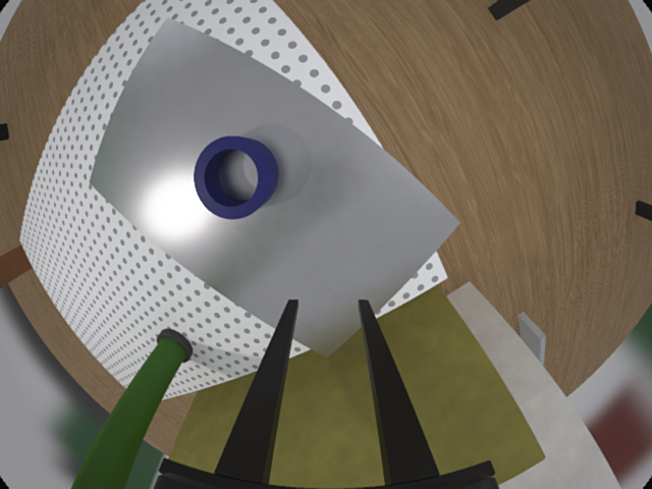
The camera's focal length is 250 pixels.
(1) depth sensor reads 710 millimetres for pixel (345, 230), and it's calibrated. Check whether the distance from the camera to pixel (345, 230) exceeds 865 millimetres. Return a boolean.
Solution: false
